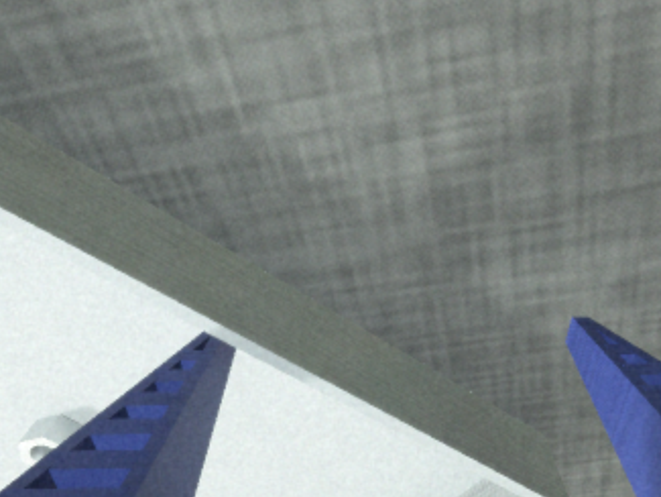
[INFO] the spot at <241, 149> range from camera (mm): 105
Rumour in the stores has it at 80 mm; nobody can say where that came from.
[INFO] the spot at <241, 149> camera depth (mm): 105
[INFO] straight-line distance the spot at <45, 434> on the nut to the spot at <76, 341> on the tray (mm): 36
